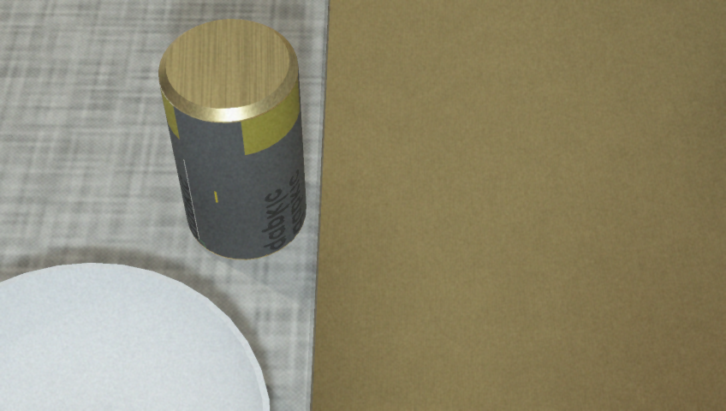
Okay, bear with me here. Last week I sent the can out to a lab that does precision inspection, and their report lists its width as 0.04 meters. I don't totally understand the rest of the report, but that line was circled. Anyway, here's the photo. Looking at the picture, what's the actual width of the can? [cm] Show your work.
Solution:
True span ≈ 4.0 cm (given)
So the width is 4.0 cm.
